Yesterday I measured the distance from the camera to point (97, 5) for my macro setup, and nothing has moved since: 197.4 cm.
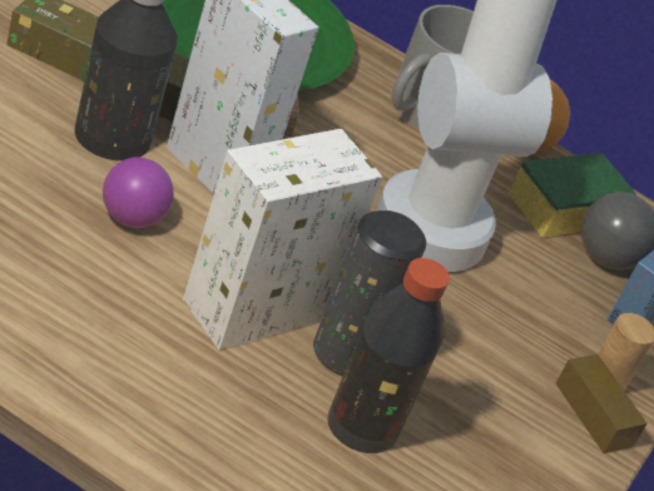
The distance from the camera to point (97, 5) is 197.4 cm.
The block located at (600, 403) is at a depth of 162.6 cm.
